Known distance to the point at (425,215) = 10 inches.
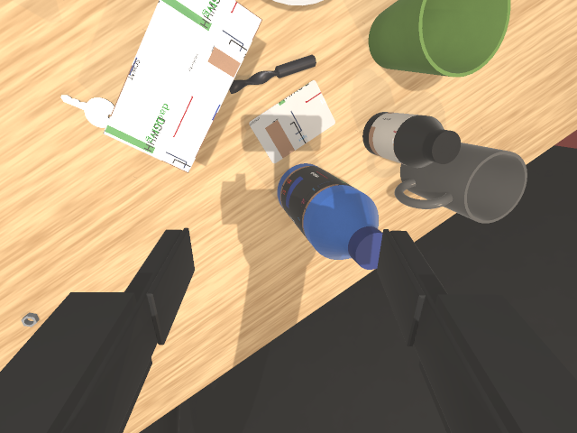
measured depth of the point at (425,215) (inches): 10
